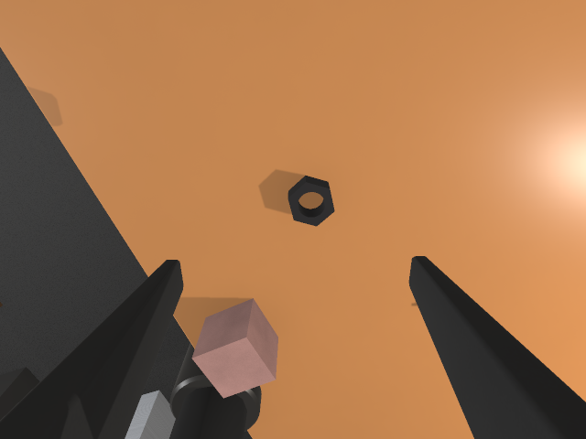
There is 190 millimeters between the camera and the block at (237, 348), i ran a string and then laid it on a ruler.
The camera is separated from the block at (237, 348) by 190 millimeters.
